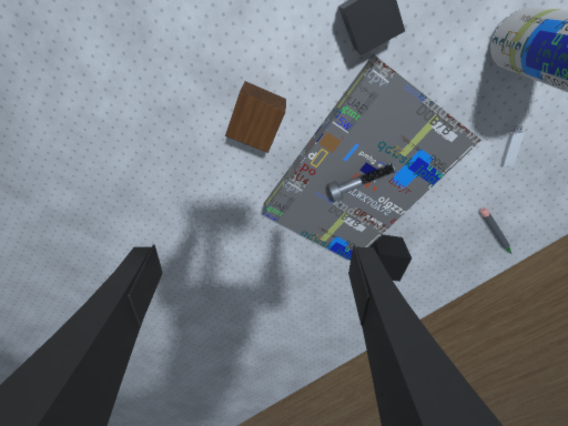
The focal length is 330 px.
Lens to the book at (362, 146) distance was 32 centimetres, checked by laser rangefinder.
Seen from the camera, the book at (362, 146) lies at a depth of 32 centimetres.
